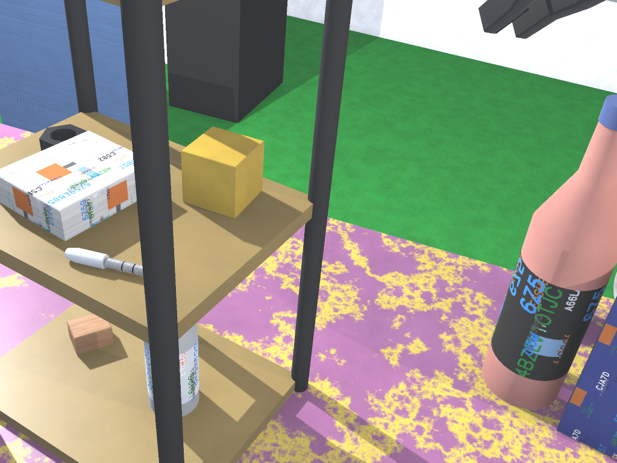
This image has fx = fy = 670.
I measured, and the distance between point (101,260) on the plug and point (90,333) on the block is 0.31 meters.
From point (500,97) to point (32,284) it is 3.93 meters.
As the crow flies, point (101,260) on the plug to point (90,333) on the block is 0.31 meters.
